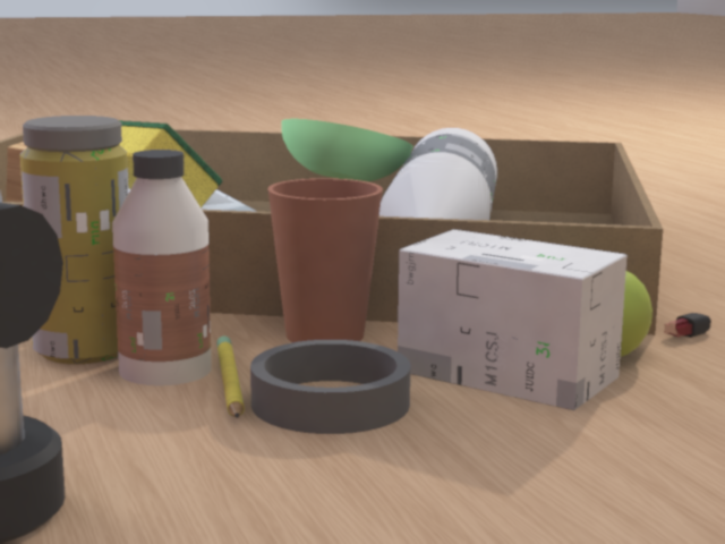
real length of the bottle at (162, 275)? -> 14 cm end to end.
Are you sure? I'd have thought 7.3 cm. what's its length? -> Somewhere around 14 cm.
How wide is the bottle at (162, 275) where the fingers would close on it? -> 5.5 cm or so.
